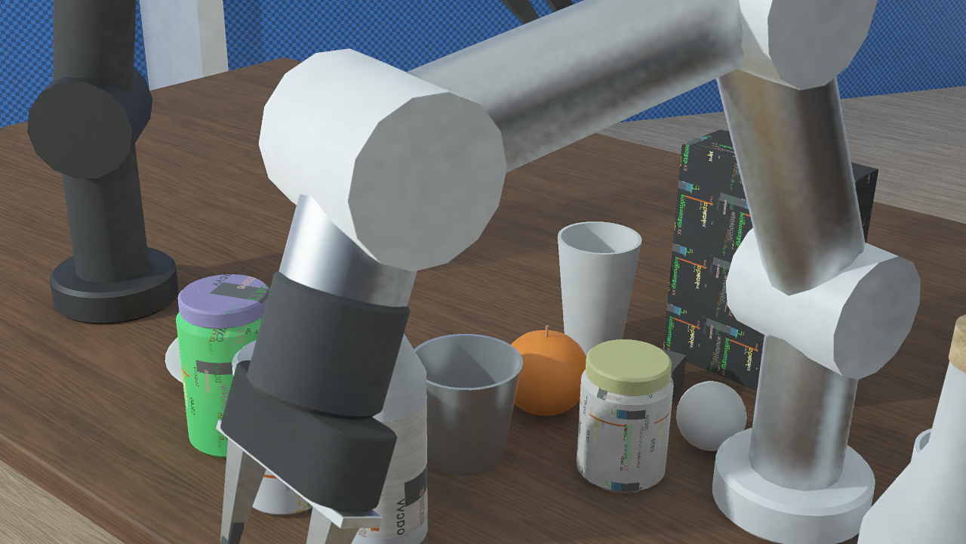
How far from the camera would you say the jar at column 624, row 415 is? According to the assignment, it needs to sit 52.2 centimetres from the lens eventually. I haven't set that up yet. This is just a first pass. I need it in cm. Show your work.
Physical size ≈ 11.7 cm
Endpoints: (619, 492), (630, 340)
Size in pixels = √((630 − 619)² + (492 − 340)²) = 152 px
Focal length ≈ 1150 px
Depth = focal length × physical size ÷ size in pixels = 1150 × 11.7 ÷ 152 = 88.5 cm
